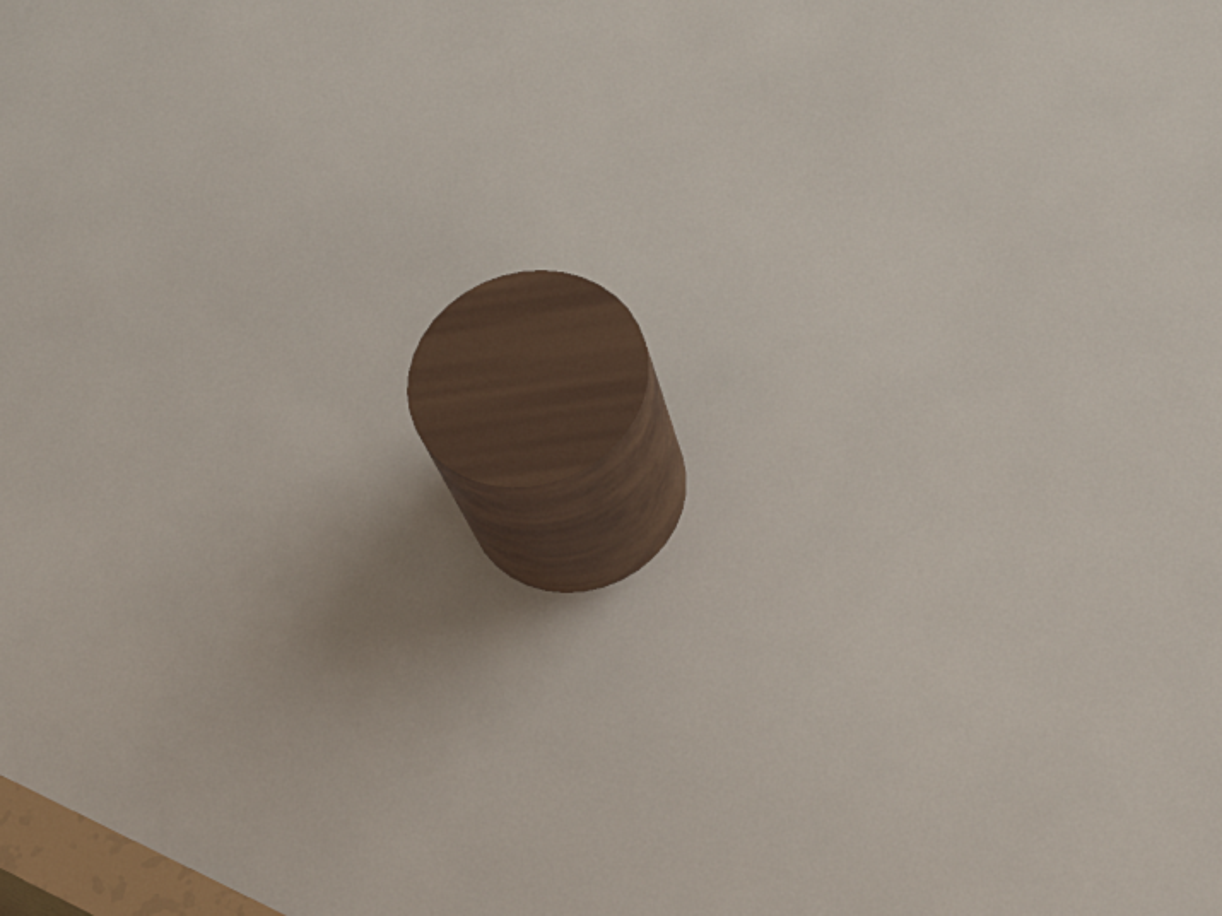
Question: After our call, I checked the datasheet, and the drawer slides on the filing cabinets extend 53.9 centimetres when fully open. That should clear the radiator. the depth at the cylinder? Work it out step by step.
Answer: Real size: about 3.8 cm
Endpoints: (437, 469), (661, 395)
Size in pixels = sqrt((661 - 437)^2 + (469 - 395)^2) = 236 px
Focal length: about 2250 px
Depth = focal length * real size / size in pixels = 2250 * 3.8 / 236 = 36.2 cm
